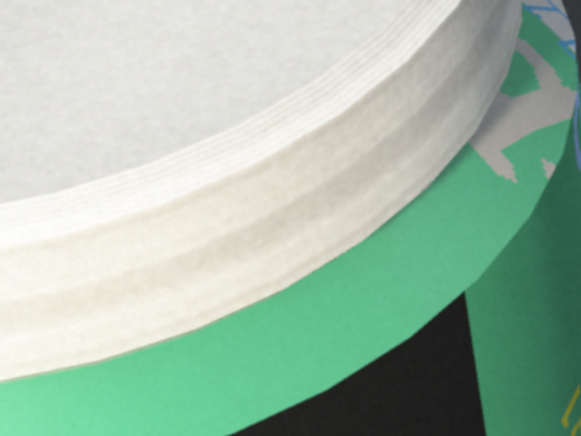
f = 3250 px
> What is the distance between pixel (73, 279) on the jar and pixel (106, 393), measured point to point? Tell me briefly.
Roughly 11 millimeters in a straight line.
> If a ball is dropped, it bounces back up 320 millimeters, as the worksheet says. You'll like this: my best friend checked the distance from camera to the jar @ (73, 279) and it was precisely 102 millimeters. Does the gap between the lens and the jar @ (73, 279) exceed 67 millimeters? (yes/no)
yes
